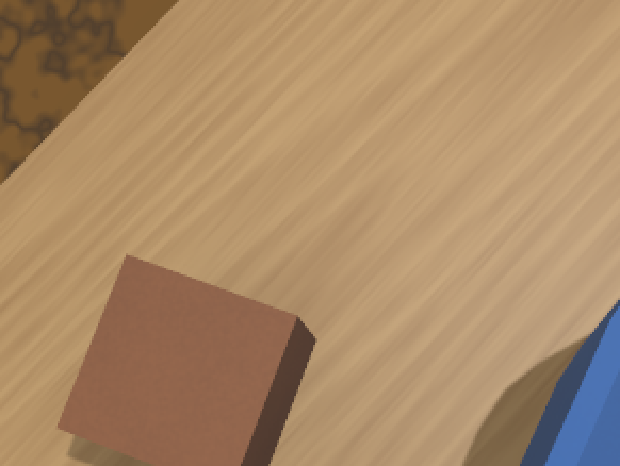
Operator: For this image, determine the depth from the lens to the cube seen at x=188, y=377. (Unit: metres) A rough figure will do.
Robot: 0.17
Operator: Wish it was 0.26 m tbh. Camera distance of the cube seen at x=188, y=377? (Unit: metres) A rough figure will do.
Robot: 0.17
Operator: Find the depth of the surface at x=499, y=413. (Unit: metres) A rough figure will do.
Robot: 0.19
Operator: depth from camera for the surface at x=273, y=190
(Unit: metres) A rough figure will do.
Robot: 0.2
